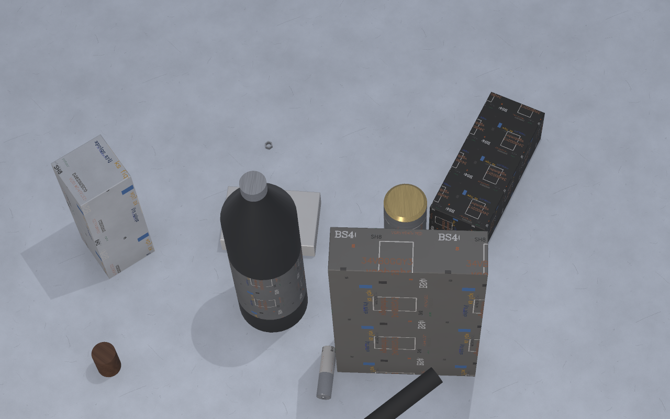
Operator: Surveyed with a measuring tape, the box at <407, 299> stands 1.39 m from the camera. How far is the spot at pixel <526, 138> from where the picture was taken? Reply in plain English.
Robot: That's 1.62 m.
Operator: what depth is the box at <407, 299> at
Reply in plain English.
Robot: No need to estimate: it's 1.39 m.
